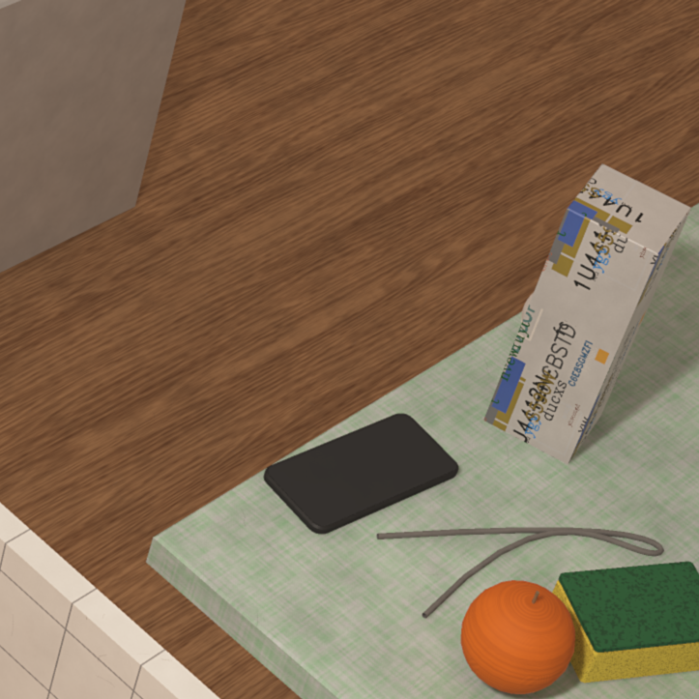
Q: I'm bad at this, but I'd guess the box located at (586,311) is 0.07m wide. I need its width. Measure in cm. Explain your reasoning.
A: Depth: about 186.0 cm
Edge pixels: (534, 292), (635, 336)
Apparent span = sqrt((635 - 534)^2 + (336 - 292)^2) = 110 px
Focal length: about 2540 px
Real span = depth * apparent span / focal length = 186.0 * 110 / 2540 = 8.1 cm
